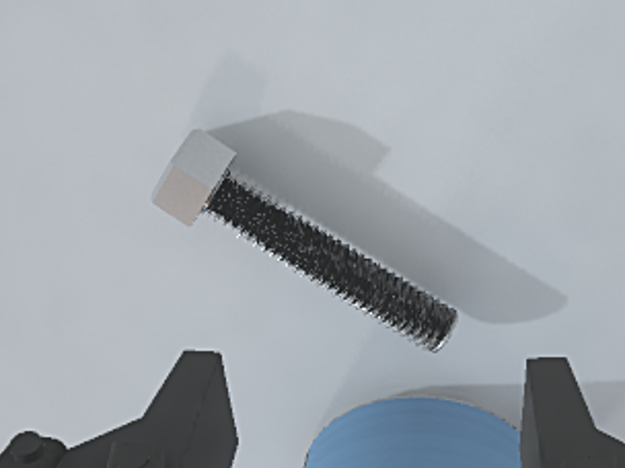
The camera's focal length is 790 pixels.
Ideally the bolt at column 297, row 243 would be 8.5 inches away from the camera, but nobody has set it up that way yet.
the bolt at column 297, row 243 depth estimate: 6.7 inches.
